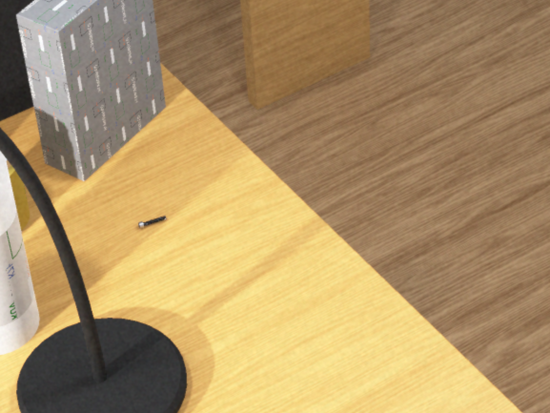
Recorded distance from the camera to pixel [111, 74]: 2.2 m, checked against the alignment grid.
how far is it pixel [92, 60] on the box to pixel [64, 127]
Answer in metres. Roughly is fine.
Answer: Approximately 0.1 m
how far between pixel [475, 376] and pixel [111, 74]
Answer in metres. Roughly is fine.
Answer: Approximately 0.6 m
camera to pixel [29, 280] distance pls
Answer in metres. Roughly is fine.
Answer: Approximately 2 m
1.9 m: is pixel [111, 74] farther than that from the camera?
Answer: Yes
